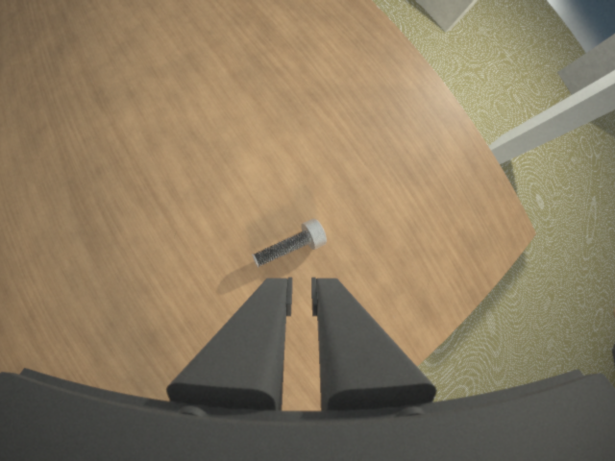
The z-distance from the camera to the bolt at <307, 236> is 0.422m.
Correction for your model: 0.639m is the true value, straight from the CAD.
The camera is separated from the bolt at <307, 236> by 0.639m.
